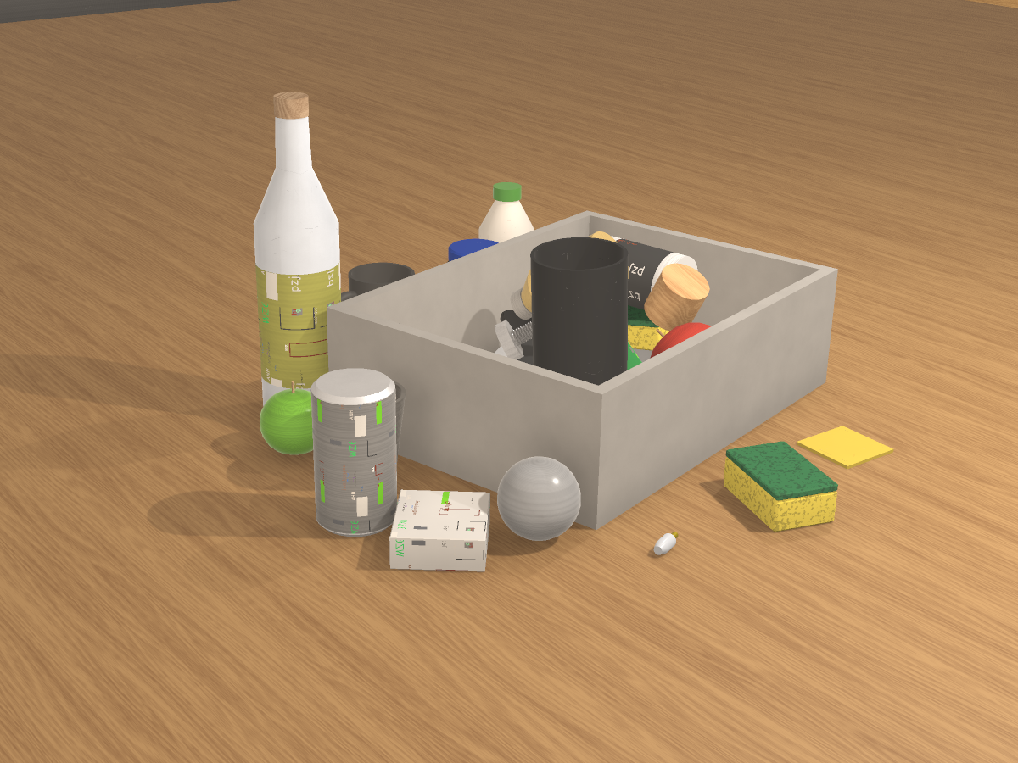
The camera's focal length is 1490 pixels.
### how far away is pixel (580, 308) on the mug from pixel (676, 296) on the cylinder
14.5 cm

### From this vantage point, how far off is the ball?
114.9 cm

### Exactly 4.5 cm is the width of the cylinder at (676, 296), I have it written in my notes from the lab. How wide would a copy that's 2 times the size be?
9 cm

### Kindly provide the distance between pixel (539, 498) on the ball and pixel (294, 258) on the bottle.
31.9 cm

